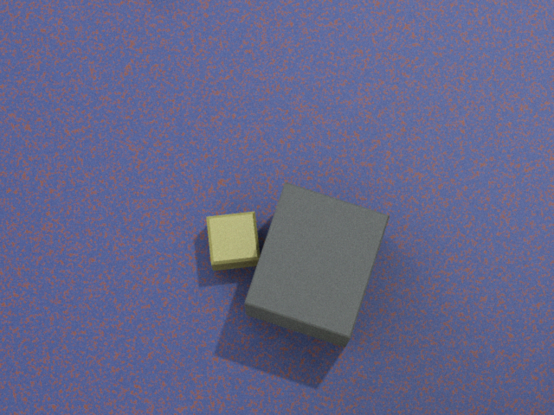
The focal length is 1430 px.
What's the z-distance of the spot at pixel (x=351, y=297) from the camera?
65.4 centimeters
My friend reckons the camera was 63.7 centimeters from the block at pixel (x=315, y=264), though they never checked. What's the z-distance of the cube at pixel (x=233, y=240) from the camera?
68.8 centimeters
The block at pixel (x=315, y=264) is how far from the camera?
65.7 centimeters
